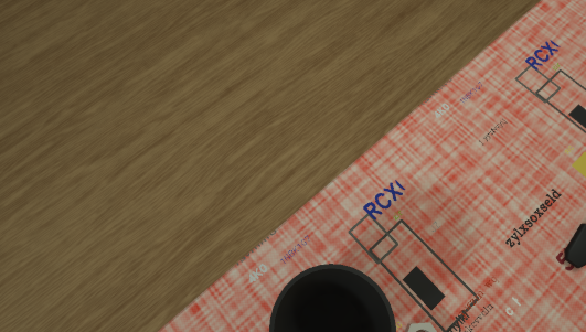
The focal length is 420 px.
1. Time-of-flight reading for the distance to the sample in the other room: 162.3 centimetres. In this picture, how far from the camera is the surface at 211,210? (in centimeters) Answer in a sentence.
That's 110.9 centimetres.
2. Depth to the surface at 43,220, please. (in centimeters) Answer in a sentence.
The depth is 113.1 centimetres.
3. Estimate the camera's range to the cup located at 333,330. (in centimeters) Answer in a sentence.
That's 32.9 centimetres.
